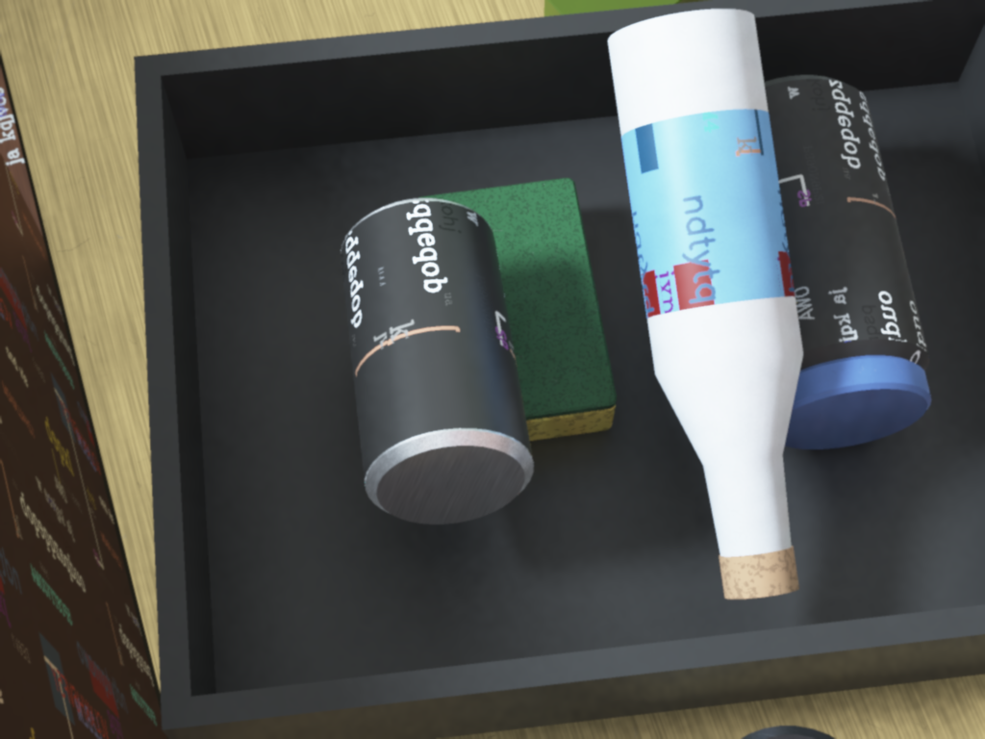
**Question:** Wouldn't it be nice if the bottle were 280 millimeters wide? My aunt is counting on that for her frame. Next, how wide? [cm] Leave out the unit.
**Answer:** 5.9

